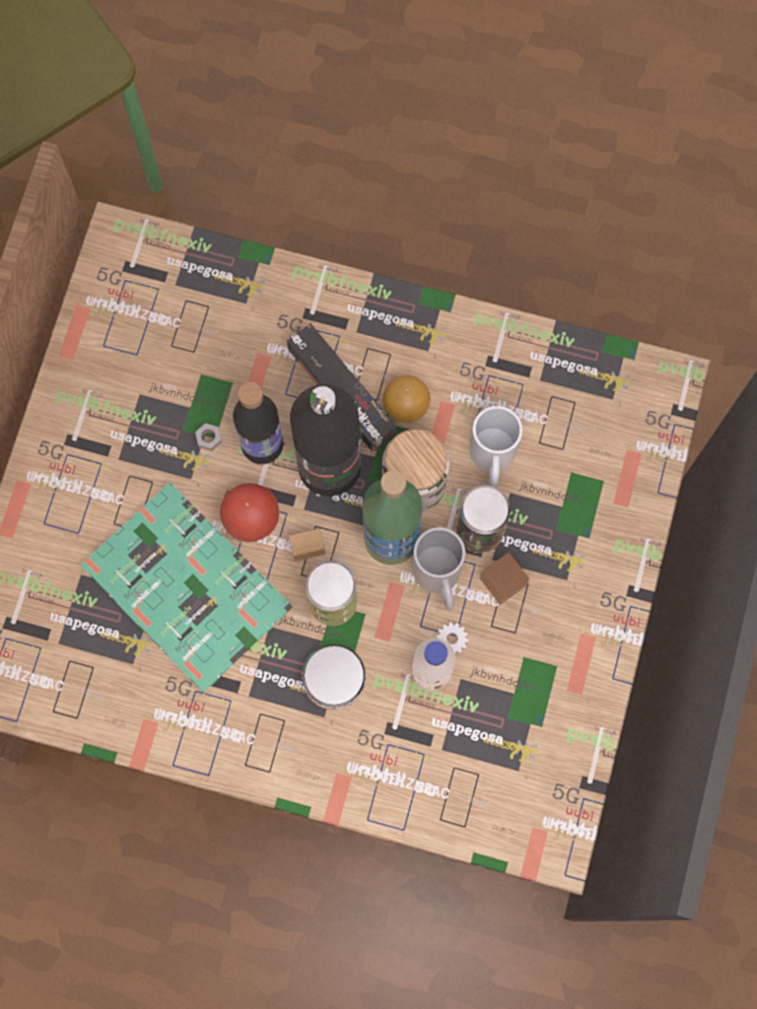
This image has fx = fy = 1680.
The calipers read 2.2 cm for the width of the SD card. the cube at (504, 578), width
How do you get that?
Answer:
Distance from the camera ≈ 225.5 cm
Edge pixels: (489, 590), (520, 566)
Span in the image = √((520 − 489)² + (590 − 566)²) = 39 px
Real span = distance from the camera × span in the image / focal length = 225.5 × 39 / 1680 = 5.2 cm
